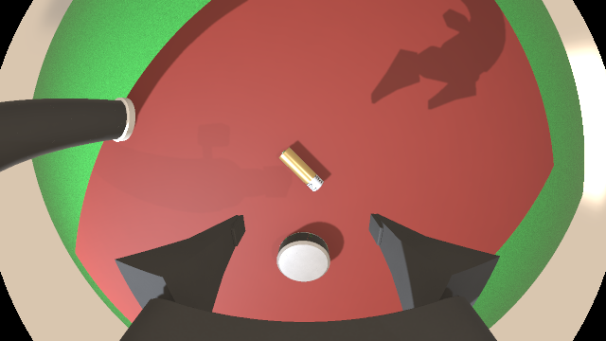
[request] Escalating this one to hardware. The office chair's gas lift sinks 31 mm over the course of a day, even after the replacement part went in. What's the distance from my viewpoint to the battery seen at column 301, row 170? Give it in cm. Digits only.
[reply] 27.2
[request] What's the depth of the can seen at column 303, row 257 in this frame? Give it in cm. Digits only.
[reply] 28.5
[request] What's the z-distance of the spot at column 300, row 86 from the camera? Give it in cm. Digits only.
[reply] 26.9
